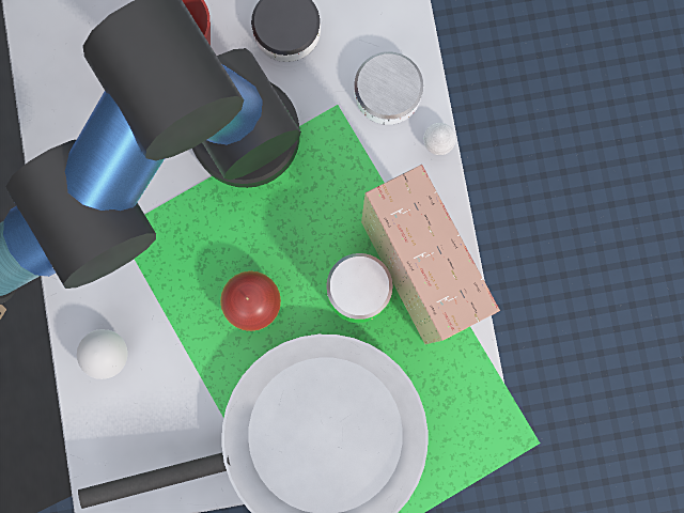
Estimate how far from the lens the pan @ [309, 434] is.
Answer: approximately 116.2 cm
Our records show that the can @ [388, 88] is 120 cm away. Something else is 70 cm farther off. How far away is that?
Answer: 190 cm
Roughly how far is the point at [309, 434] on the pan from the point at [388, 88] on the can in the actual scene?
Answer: approximately 43.8 cm
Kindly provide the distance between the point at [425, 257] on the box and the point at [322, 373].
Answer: approximately 26.6 cm
